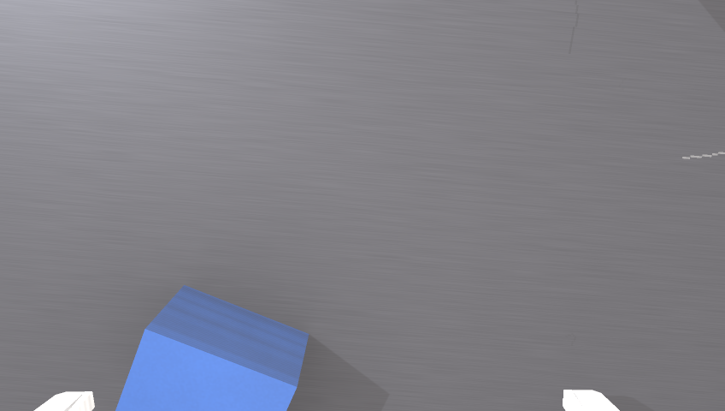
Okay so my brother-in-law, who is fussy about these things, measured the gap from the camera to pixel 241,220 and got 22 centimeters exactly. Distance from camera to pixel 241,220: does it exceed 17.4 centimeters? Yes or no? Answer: Yes.
